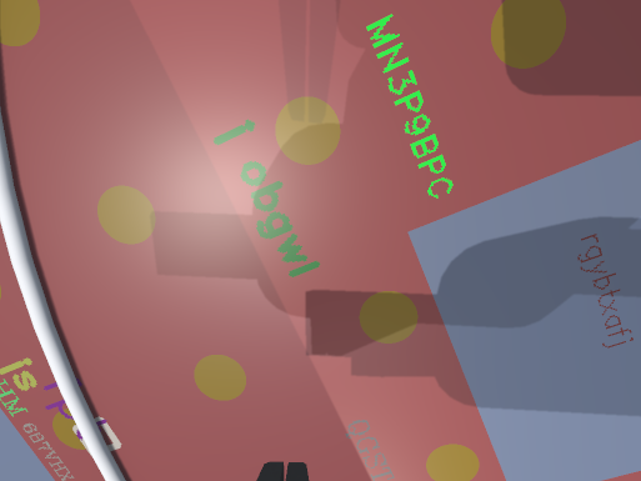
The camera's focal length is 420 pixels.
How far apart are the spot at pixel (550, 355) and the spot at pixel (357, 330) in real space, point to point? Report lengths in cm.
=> Around 5.8 cm, point to point.
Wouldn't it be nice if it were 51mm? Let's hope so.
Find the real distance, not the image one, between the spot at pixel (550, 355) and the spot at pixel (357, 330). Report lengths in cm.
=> About 5.8 cm apart.
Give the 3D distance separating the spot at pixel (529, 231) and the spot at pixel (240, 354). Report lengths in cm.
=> It's about 9.2 cm.
